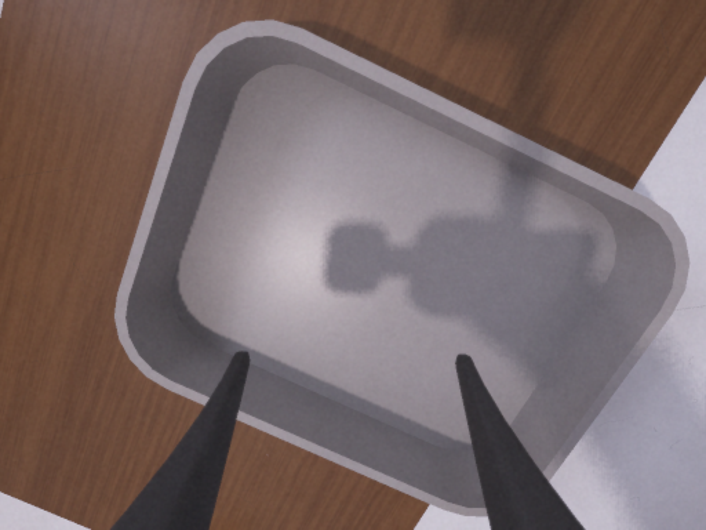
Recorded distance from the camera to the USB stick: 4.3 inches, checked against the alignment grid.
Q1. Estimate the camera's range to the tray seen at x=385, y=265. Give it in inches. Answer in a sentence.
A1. The tray seen at x=385, y=265 sits 8.5 inches from the camera.

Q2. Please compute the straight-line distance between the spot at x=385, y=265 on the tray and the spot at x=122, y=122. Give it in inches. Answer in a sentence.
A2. From the spot at x=385, y=265 on the tray to the spot at x=122, y=122 it is 6.5 inches.

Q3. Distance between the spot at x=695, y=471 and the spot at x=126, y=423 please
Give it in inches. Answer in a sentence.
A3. The segment joining the spot at x=695, y=471 and the spot at x=126, y=423 has a length of 14.5 inches.

